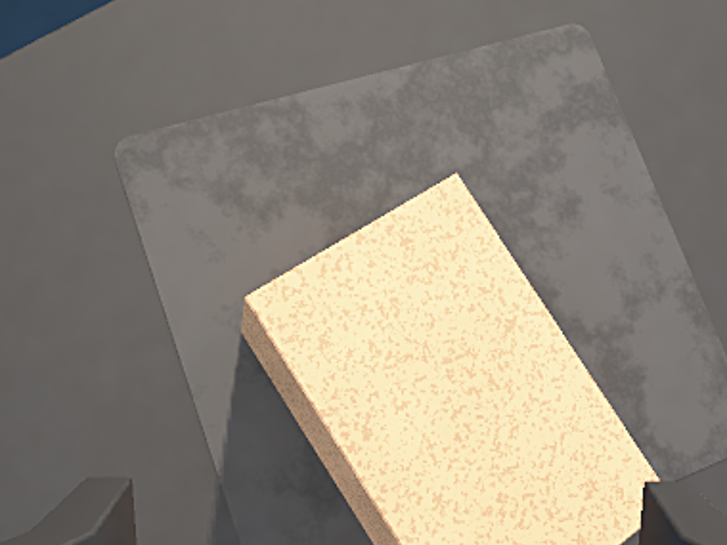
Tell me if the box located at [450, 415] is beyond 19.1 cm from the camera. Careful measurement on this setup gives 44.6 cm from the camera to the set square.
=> yes
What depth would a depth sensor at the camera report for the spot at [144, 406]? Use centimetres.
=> 33.4
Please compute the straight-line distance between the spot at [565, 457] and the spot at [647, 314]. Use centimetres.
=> 13.6
